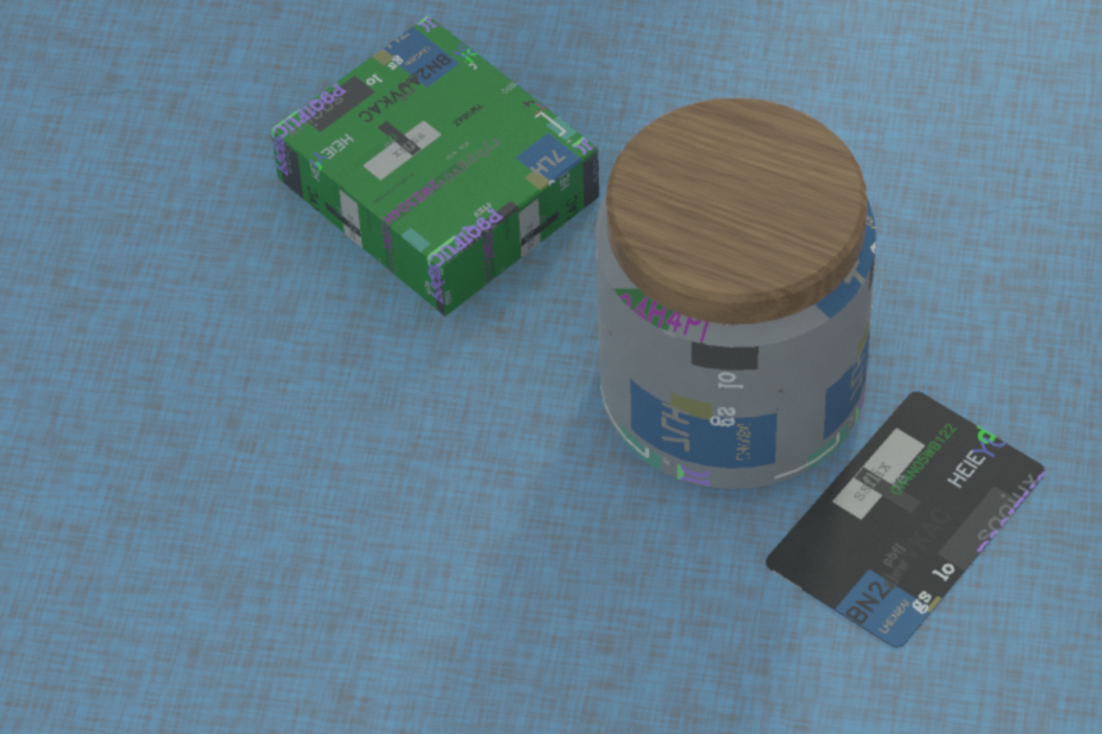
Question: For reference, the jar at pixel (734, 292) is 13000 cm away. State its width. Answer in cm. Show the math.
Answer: 13000 cm can't be right, so I'll go by the picture.
Distance from the camera ≈ 113.3 cm
Opposite edges: (598, 293), (872, 293)
Span in the image = 872 - 598 = 274 px
Focal length ≈ 3630 px
Physical span = distance from the camera * span in the image / focal length = 113.3 * 274 / 3630 = 8.6 cm
